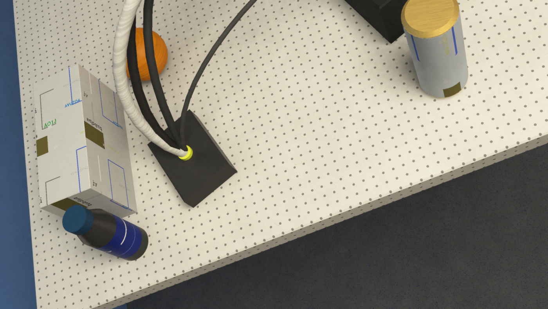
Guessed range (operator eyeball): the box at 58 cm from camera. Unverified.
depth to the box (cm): 70
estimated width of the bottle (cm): 4
